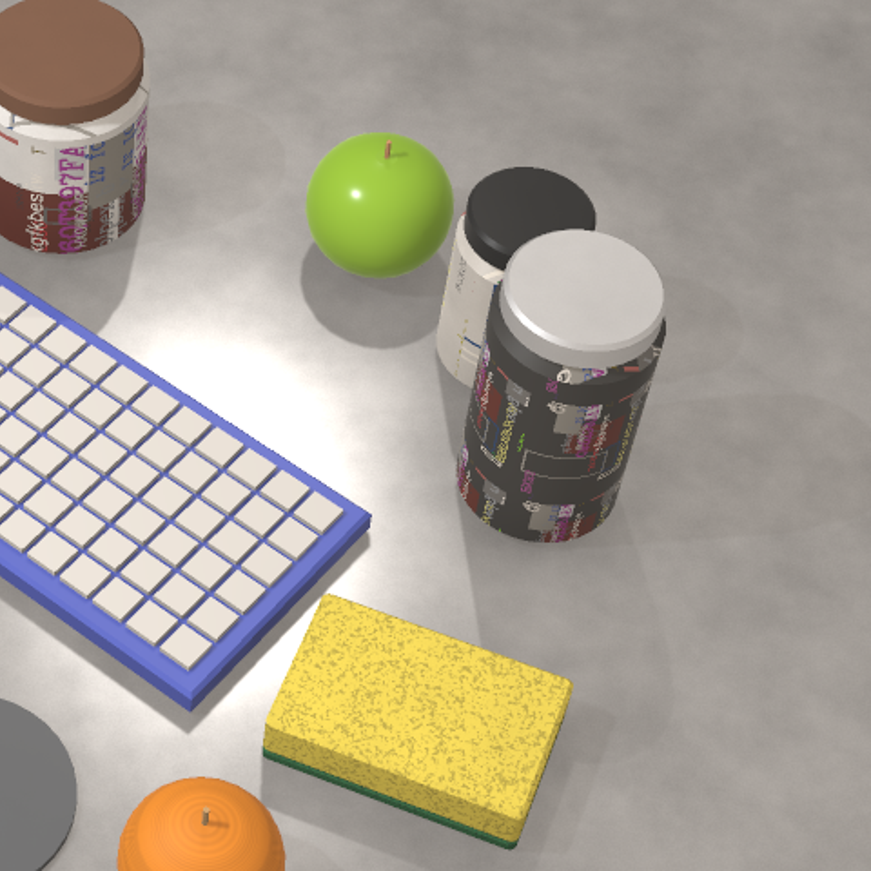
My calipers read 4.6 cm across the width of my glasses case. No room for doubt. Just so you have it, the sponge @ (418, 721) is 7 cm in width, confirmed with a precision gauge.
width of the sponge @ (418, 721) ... 7 cm
